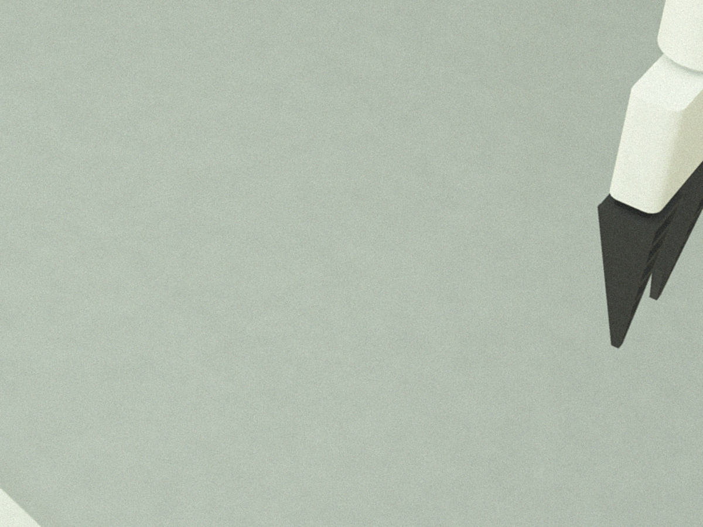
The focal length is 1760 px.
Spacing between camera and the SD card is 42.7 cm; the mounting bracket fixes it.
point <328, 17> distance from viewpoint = 331.7 cm.
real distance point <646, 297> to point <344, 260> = 49.4 cm.
